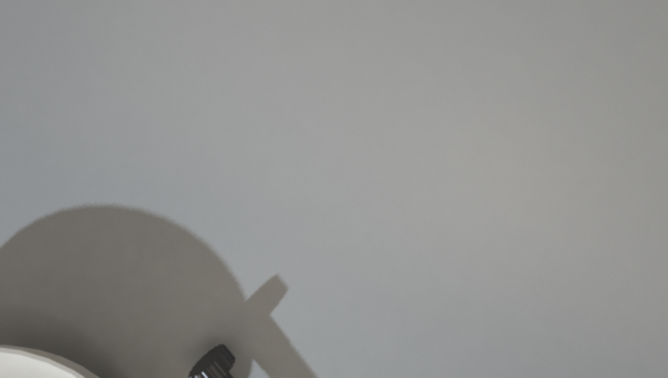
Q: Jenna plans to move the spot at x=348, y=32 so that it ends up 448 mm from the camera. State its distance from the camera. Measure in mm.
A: It's 238 millimeters away.
